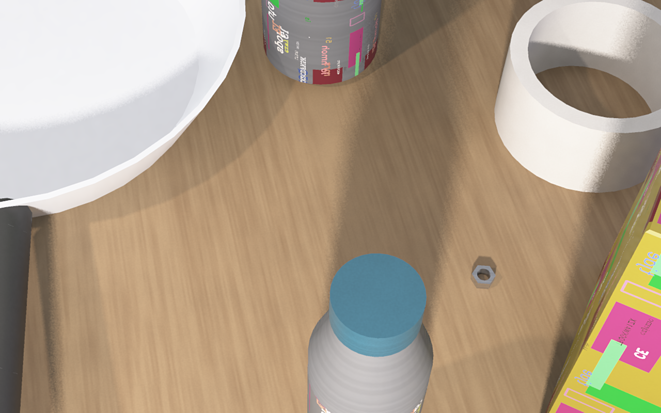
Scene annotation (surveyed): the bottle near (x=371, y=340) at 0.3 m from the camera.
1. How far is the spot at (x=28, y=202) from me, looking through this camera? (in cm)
42.9
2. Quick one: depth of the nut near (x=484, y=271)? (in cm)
46.4
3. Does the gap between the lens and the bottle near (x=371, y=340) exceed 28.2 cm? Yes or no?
yes
